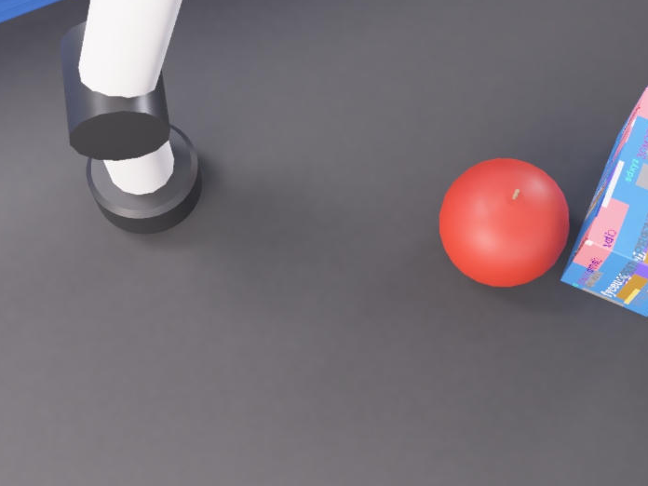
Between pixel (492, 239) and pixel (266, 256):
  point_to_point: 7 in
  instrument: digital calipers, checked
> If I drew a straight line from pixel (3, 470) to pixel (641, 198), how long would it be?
19.2 in
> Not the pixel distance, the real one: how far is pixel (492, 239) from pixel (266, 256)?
7 in
